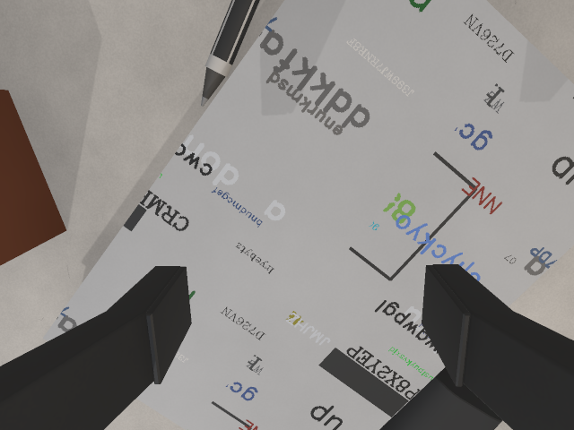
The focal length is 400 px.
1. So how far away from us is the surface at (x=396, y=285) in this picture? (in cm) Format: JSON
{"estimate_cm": 16.2}
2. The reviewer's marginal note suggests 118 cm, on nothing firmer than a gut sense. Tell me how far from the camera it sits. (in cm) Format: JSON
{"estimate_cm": 16.2}
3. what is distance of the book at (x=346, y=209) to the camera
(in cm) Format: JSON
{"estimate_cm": 15.4}
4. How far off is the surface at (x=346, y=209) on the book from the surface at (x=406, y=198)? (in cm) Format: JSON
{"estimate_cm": 2.3}
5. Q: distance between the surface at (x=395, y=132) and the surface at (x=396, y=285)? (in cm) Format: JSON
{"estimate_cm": 6.1}
